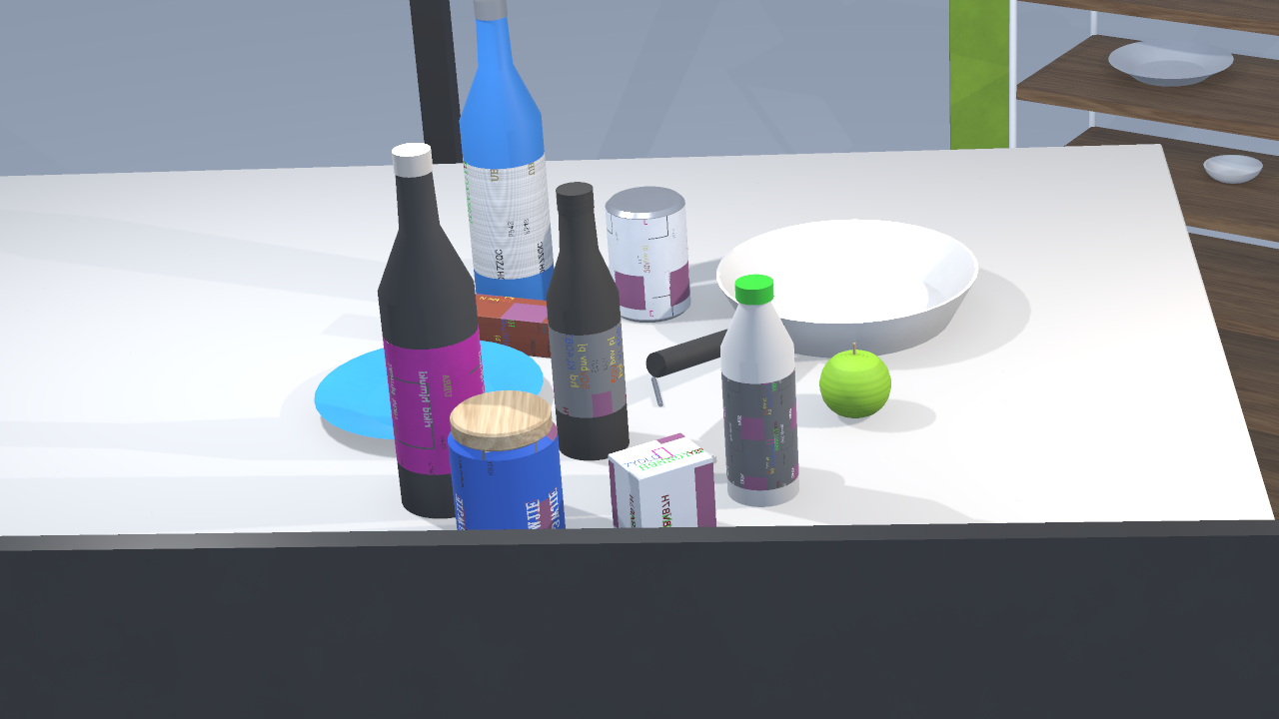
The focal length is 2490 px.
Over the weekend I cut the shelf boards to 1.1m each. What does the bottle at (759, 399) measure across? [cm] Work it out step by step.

Depth ≈ 194.5 cm
Edges: (723, 392), (795, 389)
Size in the image = √((795 − 723)² + (392 − 389)²) = 72 px
True size = depth × size in the image / focal length = 194.5 × 72 / 2490 = 5.6 cm
